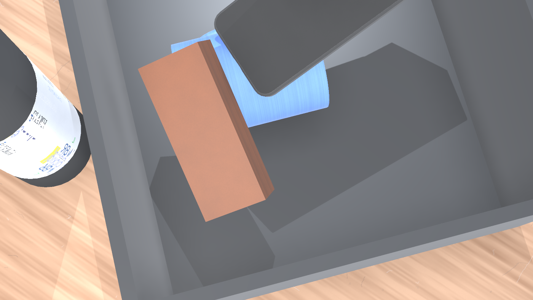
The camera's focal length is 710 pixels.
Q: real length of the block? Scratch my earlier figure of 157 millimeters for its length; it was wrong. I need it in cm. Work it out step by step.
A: Distance from the camera ≈ 50.4 cm
Edges: (173, 52), (240, 208)
Size in the image = √((240 - 173)² + (208 - 52)²) = 170 px
True size = distance from the camera × size in the image / focal length = 50.4 × 170 / 710 = 12.1 cm
